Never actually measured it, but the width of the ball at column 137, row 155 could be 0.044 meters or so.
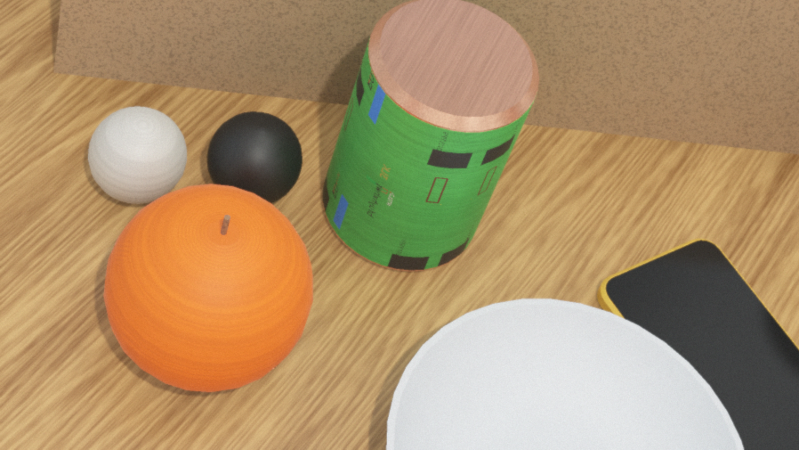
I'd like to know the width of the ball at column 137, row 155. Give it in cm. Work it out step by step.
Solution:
Depth ≈ 71.1 cm
Edges: (88, 155), (186, 155)
Span in the image = 186 - 88 = 98 px
Focal length ≈ 1640 px
Actual span = depth × span in the image / focal length = 71.1 × 98 / 1640 = 4.2 cm
